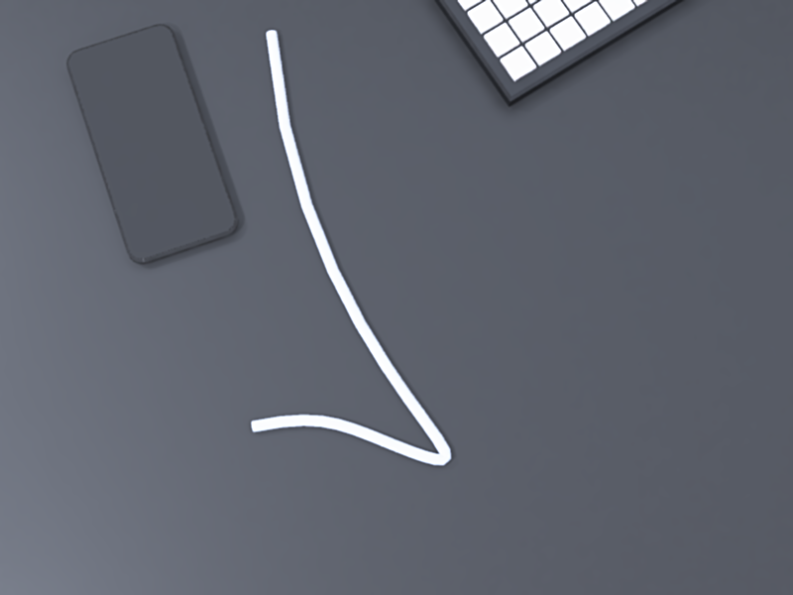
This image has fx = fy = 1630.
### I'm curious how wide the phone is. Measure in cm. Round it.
Roughly 7 cm.

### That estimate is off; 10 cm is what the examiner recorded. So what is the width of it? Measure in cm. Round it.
10 cm.

